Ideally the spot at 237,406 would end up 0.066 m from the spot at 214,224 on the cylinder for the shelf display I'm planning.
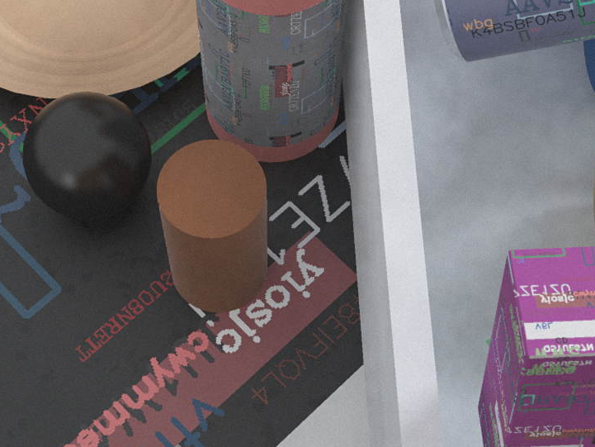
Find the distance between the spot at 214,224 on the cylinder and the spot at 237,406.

The segment joining the spot at 214,224 on the cylinder and the spot at 237,406 has a length of 0.095 m.

